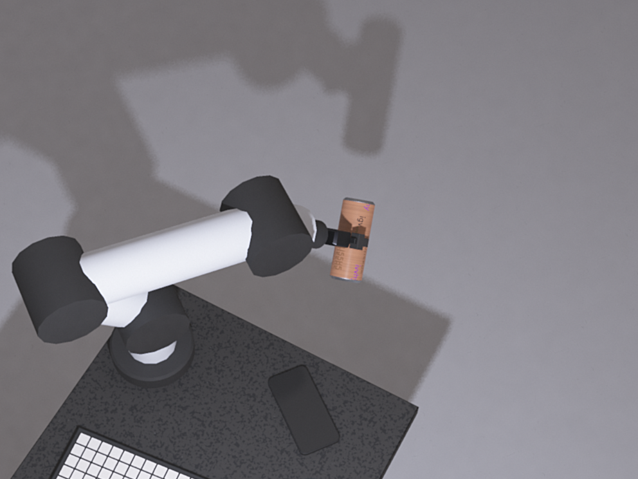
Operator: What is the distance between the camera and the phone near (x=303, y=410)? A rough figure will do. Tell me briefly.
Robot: Approximately 6 ft.
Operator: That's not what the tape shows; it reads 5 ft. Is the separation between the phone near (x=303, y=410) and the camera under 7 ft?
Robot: yes
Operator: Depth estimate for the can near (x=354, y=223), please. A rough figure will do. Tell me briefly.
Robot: 5 ft from the camera.
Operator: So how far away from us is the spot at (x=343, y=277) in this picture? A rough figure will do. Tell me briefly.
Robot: 5 ft.
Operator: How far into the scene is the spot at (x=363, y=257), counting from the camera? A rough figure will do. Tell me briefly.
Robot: The camera is 5 ft from the spot at (x=363, y=257).
